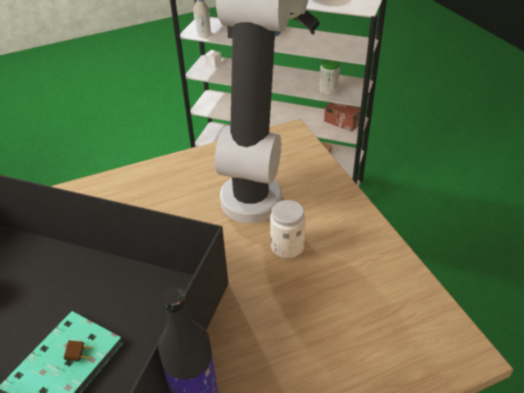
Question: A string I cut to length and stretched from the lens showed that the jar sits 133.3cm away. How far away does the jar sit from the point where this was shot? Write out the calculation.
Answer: Depth ≈ 133.3 cm (as stated)
So the depth is 133.3 cm.
